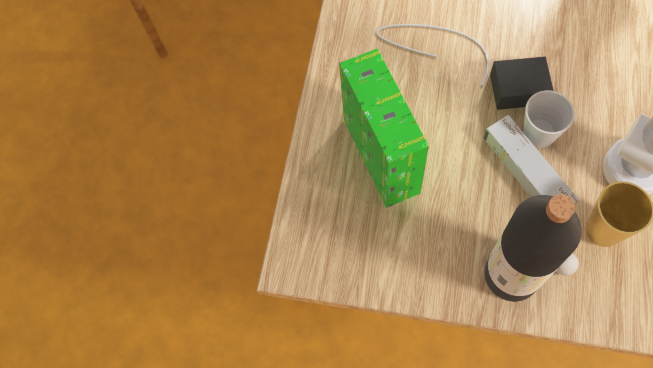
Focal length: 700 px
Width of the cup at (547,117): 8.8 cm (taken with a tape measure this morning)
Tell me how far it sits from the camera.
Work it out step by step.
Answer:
True span ≈ 8.8 cm (as stated)
Edge pixels: (525, 135), (566, 97)
Apparent span = √((566 - 525)² + (135 - 97)²) = 56 px
Distance from the camera = focal length × true span / apparent span = 700 × 8.8 / 56 = 110.0 cm
